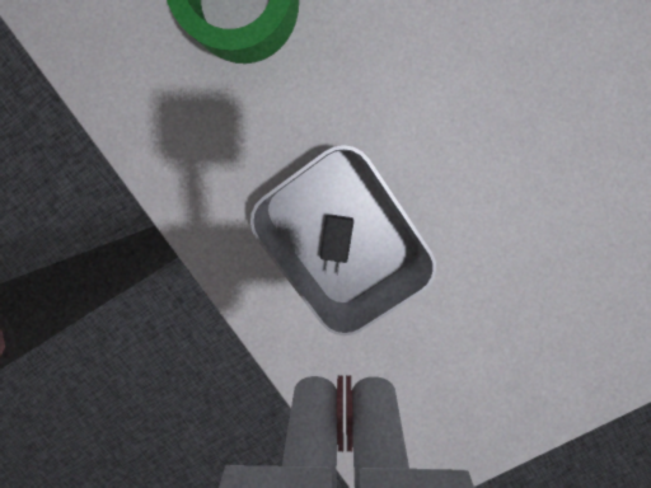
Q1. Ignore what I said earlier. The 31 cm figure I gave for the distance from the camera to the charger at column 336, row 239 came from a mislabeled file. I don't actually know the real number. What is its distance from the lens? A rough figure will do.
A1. Maybe 38 cm.

